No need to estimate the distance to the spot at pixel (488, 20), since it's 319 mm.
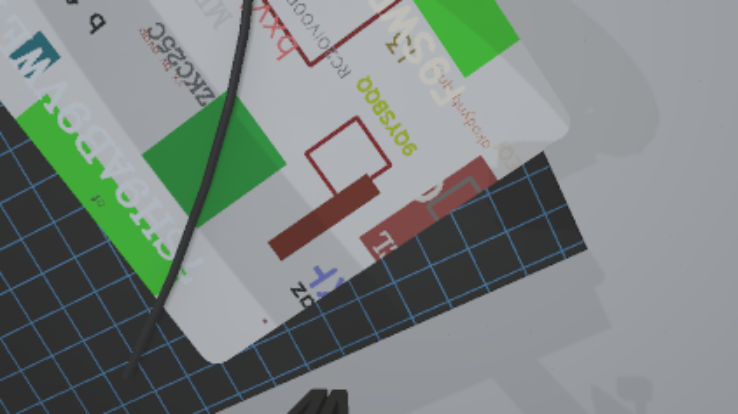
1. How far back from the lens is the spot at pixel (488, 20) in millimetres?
319
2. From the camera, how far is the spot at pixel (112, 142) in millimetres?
370
